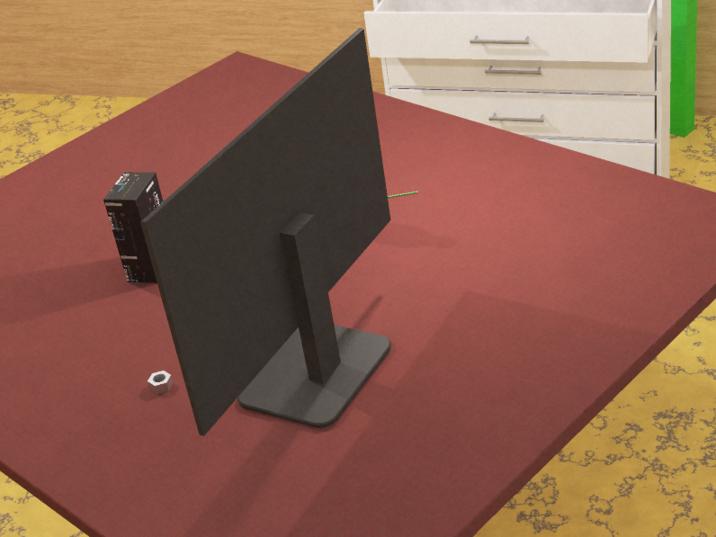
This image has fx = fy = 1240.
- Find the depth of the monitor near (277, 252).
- The depth of the monitor near (277, 252) is 1.74 meters.
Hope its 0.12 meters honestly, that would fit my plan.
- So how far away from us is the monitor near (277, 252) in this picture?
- Relative to the camera, the monitor near (277, 252) sits at a depth of 1.74 meters.
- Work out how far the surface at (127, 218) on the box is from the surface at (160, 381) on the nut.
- The direct distance between the surface at (127, 218) on the box and the surface at (160, 381) on the nut works out to 0.32 meters.
